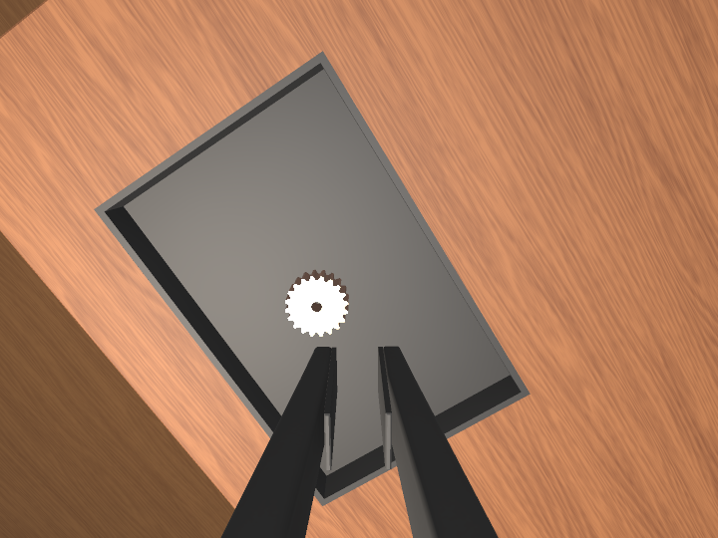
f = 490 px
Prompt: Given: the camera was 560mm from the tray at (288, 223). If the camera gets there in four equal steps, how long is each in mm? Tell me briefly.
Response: Going by the figure you gave, it's 140mm.

